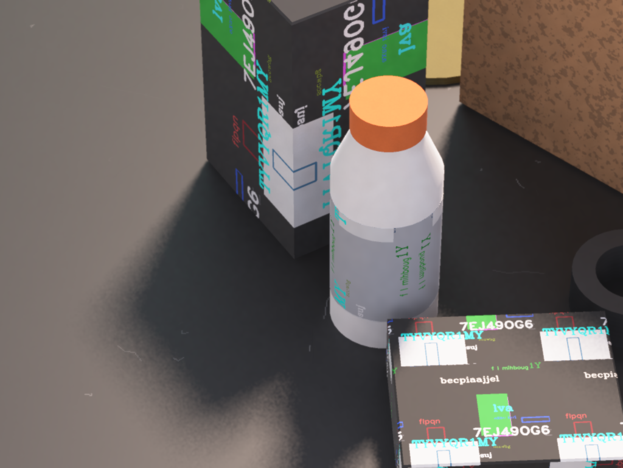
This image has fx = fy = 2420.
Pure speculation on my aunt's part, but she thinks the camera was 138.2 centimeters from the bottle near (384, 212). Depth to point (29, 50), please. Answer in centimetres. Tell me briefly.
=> Estimated at 112.8 centimeters.
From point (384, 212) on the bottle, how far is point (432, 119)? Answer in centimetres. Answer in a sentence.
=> The distance is about 16.4 centimeters.
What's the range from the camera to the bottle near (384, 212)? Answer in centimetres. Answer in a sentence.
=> The camera is 93.6 centimeters from the bottle near (384, 212).
